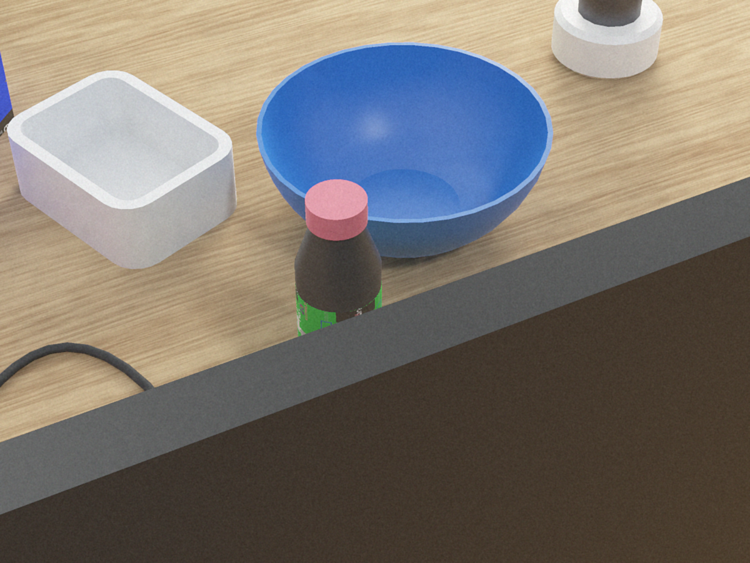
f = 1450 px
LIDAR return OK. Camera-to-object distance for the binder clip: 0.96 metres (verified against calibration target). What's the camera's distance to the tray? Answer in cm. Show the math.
Actual size ≈ 13.5 cm
Opposite edges: (38, 103), (211, 228)
Size in pixels = √((211 − 38)² + (228 − 103)²) = 213 px
Distance = focal length × actual size ÷ size in pixels = 1450 × 13.5 ÷ 213 = 91.9 cm
